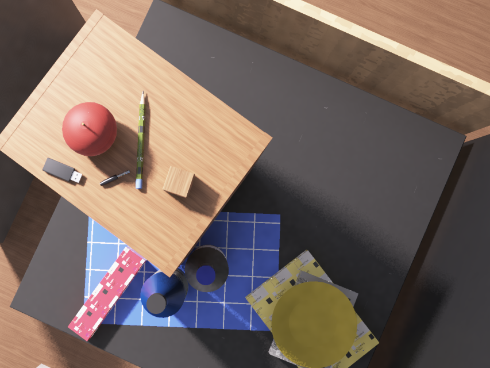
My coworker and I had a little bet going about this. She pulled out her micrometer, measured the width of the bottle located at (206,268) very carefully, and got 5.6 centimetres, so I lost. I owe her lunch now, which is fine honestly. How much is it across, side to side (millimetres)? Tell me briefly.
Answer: According to the information above, 56 millimetres.
